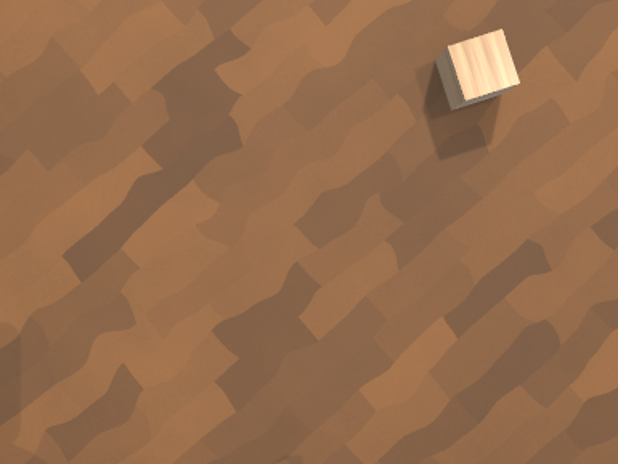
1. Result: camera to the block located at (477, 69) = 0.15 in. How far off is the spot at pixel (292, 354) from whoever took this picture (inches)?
About 8.6 in.
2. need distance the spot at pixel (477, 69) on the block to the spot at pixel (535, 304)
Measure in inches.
About 3 in.
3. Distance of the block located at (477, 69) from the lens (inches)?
Roughly 8 in. The 0.15 in figure must have the wrong number or unit.
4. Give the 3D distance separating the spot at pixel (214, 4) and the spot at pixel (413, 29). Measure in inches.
About 2.5 in.
